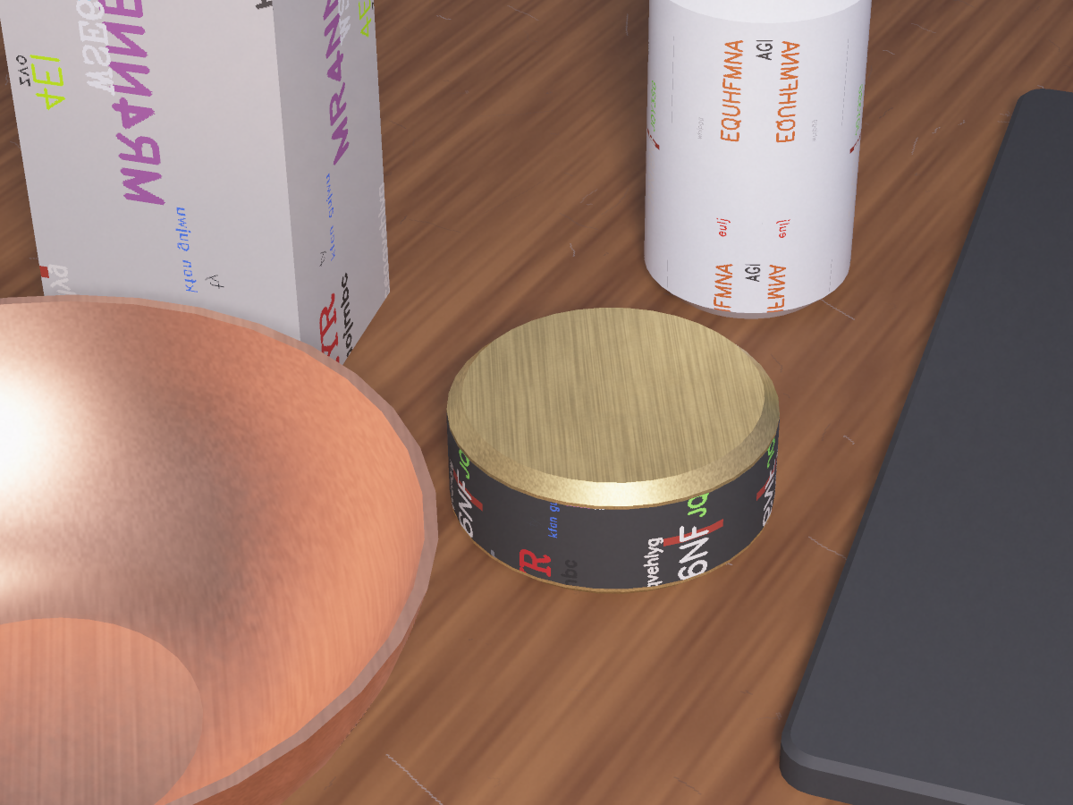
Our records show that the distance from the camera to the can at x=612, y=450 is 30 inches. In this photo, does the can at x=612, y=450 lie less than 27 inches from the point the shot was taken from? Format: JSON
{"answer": false}
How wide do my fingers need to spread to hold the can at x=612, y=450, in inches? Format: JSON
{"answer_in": 4}
